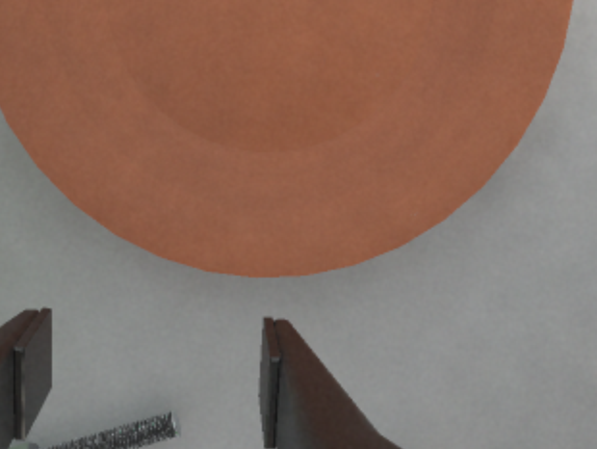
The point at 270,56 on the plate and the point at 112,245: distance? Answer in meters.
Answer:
~0.102 meters
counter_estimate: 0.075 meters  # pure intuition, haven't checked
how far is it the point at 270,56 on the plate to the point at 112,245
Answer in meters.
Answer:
~0.102 meters
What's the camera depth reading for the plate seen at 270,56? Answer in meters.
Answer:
~0.34 meters
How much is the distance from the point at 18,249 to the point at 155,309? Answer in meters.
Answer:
~0.063 meters
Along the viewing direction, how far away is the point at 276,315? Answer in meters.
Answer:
~0.363 meters
